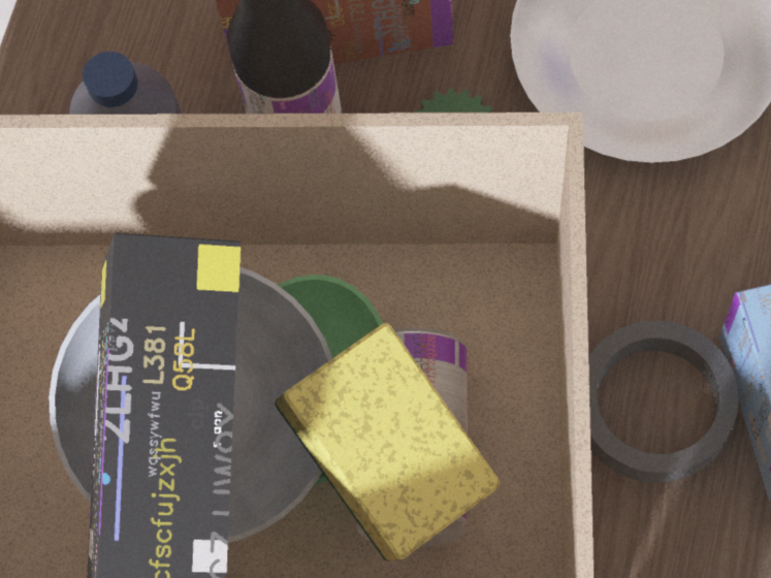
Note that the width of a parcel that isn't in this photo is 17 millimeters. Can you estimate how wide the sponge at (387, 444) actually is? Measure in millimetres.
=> Around 78 millimeters.
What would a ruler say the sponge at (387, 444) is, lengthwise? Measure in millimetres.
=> Around 111 millimeters.
